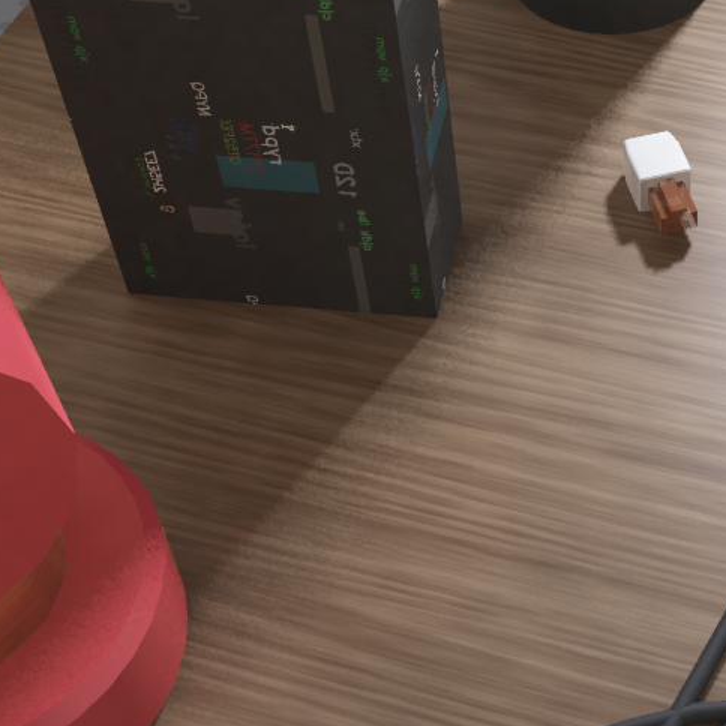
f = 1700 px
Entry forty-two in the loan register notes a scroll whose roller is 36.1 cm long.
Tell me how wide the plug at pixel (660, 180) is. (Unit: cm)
1.9 cm.

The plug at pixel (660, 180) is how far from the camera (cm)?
53 cm.

